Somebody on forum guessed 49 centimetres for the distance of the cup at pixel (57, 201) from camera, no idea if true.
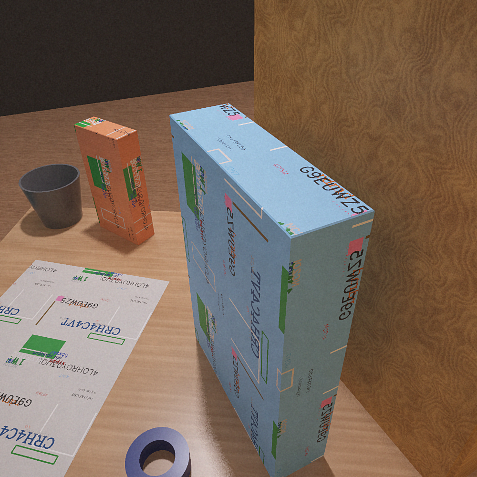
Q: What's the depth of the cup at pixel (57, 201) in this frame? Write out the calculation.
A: Actual size ≈ 10.7 cm
Endpoints: (48, 164), (52, 228)
Size in the image = √((52 - 48)² + (228 - 164)²) = 64 px
Focal length ≈ 430 px
Distance from the camera = focal length × actual size / size in the image = 430 × 10.7 / 64 = 71.9 cm
